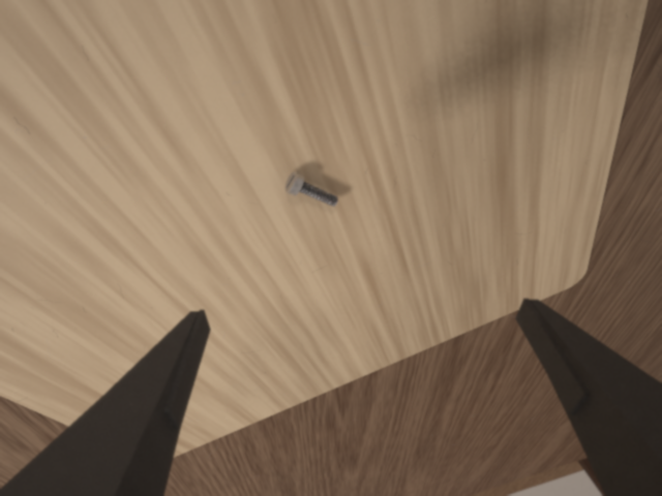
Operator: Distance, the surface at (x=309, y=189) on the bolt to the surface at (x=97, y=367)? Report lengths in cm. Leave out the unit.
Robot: 18
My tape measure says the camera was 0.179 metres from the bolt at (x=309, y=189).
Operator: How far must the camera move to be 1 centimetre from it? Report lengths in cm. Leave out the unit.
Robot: 16.9
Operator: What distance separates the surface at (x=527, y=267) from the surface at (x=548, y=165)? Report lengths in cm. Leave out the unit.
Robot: 8.9
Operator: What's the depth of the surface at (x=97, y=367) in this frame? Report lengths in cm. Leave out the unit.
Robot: 23
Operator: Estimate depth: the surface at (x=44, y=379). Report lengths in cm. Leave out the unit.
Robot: 22.5
